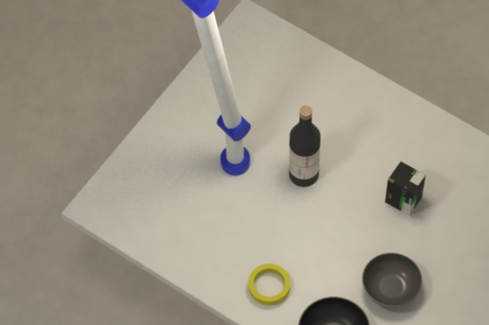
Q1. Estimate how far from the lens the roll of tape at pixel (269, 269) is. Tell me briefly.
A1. 4m from the camera.

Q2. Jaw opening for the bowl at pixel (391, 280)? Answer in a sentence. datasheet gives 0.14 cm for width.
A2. 0.14 cm can't be right. It looks like about 0.14m.

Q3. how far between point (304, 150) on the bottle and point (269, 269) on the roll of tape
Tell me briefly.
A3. Around 0.3m.

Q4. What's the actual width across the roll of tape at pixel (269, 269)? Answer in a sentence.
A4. It's about 0.1m across.

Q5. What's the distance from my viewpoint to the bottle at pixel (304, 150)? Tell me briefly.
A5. Close to 3.96m.

